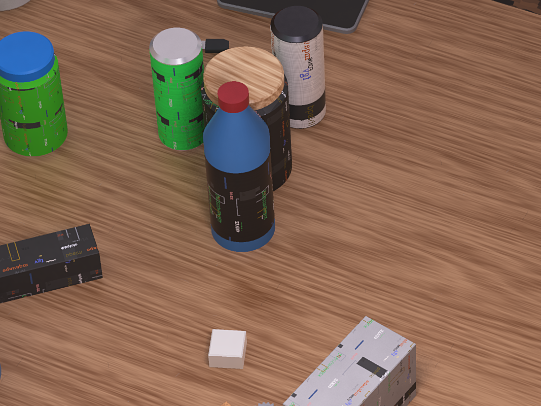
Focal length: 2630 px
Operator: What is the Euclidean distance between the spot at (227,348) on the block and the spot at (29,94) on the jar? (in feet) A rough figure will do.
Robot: ~1 foot
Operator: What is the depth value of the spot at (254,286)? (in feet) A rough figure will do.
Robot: ~9 feet
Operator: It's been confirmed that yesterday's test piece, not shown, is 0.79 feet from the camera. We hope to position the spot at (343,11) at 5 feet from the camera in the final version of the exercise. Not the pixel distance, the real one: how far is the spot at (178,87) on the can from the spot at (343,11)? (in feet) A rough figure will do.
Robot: ~1 foot
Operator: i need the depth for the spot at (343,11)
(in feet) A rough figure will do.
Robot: ~9 feet
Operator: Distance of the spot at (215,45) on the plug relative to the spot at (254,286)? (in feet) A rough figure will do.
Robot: ~1 foot
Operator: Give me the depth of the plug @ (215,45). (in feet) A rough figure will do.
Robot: ~9 feet
